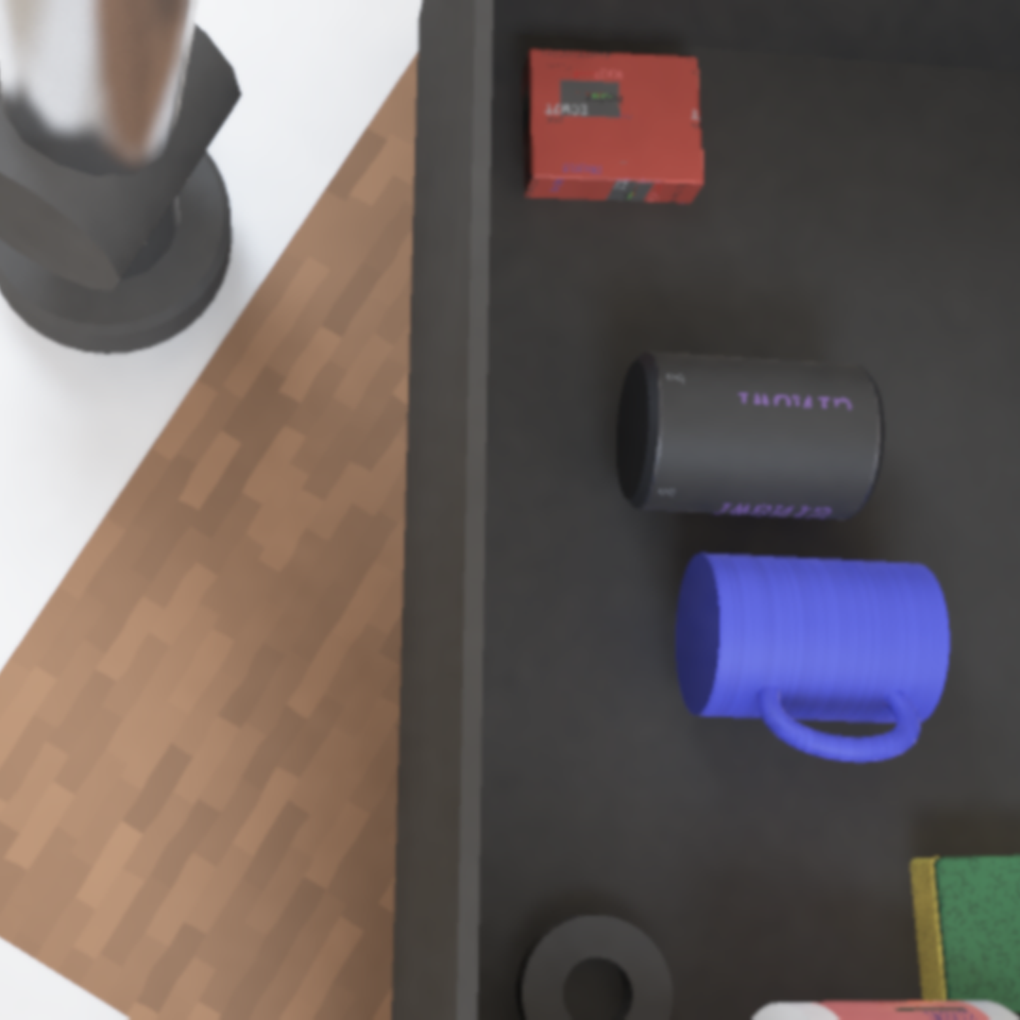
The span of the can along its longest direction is 122mm.
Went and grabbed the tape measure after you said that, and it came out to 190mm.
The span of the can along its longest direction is 190mm.
